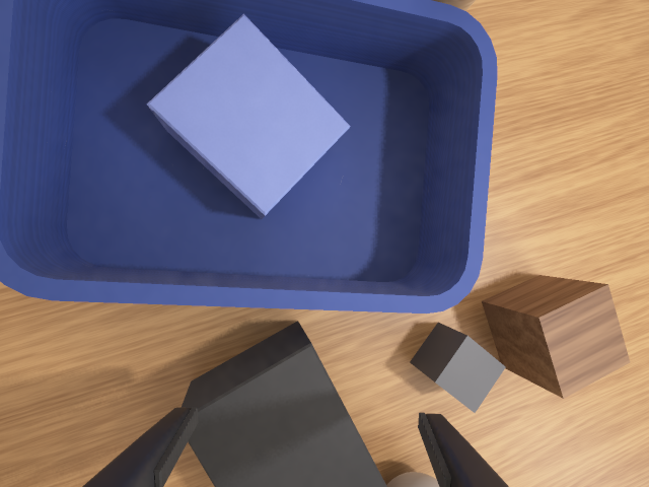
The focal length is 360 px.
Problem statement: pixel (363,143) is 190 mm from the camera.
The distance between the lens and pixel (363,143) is 190 mm.
